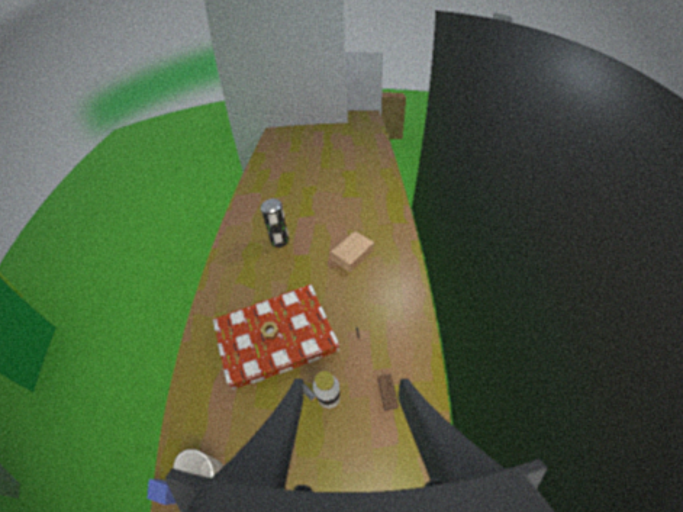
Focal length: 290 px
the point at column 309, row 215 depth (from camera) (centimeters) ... 85.1
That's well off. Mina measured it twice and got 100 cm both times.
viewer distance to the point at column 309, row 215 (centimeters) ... 100
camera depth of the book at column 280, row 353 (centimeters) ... 63
